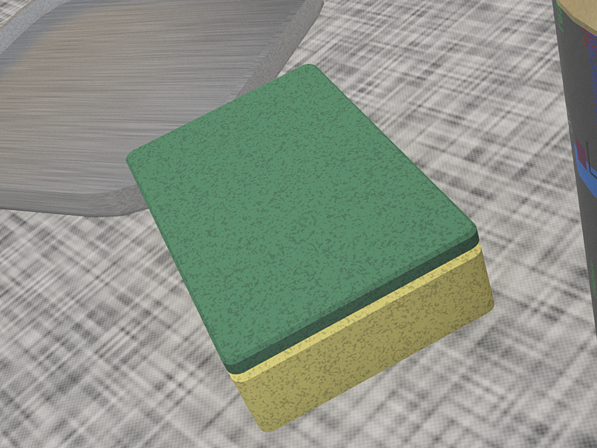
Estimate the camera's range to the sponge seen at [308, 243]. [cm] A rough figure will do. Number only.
24
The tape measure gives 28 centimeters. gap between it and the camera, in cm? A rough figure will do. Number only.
28
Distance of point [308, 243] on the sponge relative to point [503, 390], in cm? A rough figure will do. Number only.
7
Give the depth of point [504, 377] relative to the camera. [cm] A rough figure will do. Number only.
27
